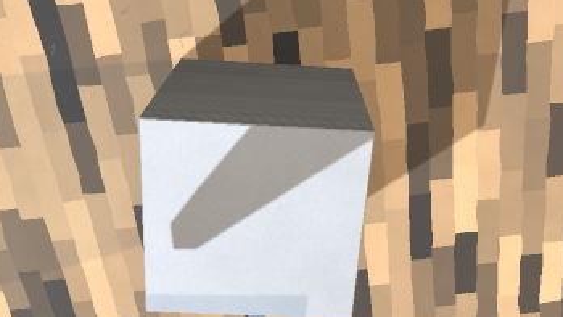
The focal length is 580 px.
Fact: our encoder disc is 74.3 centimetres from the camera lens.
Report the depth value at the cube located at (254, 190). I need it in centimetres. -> 14.6 centimetres.
